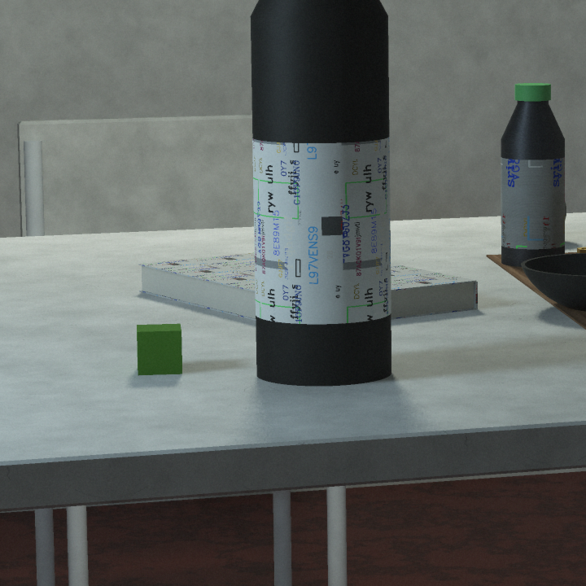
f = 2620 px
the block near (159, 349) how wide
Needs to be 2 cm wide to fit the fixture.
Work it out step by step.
Distance from the camera ≈ 170.8 cm
Endpoints: (137, 349), (181, 349)
Apparent size = 181 − 137 = 44 px
True size = distance from the camera × apparent size ÷ focal length = 170.8 × 44 ÷ 2620 = 2.9 cm
